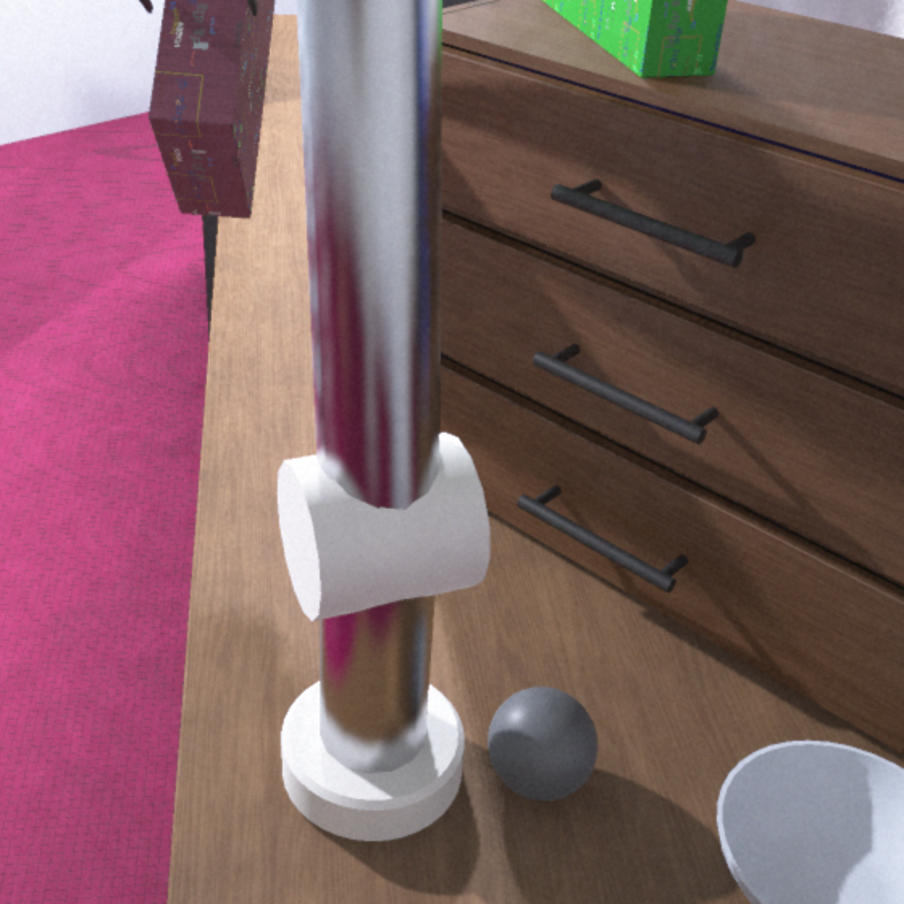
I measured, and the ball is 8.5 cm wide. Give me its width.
You said it's 8.5 cm.
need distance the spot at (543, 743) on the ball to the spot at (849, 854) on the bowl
I get 25.5 cm.
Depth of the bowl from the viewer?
The camera is 92.6 cm from the bowl.
